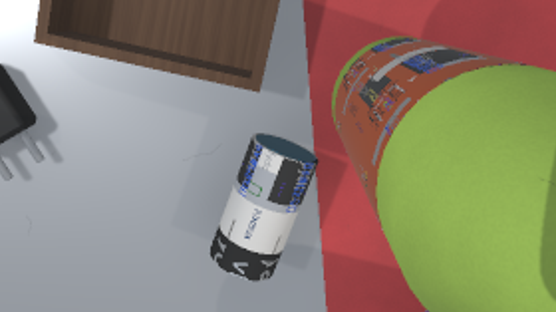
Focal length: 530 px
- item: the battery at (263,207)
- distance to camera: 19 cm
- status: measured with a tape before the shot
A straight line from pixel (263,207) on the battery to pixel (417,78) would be 8.7 cm long.
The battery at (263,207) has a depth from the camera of 19 cm.
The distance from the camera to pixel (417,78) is 11.9 cm.
